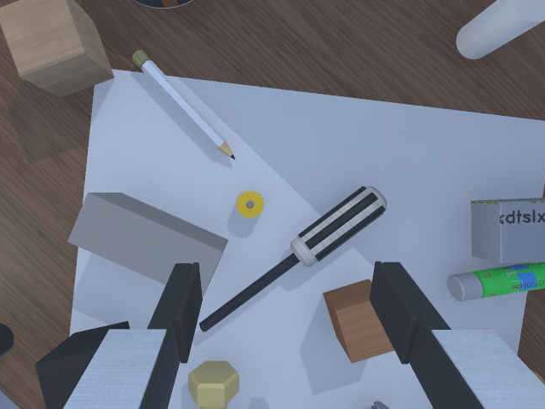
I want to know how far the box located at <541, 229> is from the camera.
214 mm
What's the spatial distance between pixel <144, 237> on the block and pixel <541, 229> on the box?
252 mm
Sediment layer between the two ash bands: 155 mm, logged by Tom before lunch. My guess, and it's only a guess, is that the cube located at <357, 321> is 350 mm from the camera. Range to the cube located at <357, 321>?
200 mm
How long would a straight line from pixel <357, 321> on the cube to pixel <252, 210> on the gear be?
98 mm
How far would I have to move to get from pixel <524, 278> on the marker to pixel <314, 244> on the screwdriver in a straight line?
146 mm
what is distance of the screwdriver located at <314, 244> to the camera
209 mm
